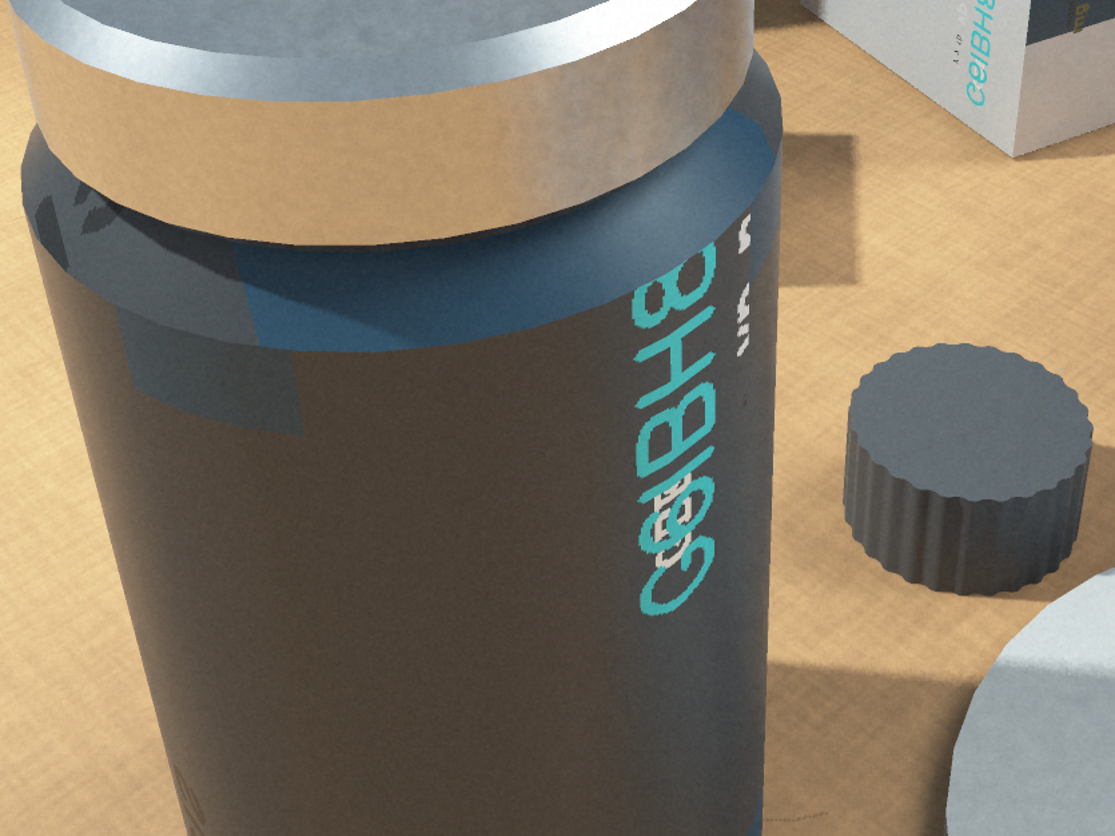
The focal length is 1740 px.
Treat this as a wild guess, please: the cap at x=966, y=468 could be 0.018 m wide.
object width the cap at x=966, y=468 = 0.03 m
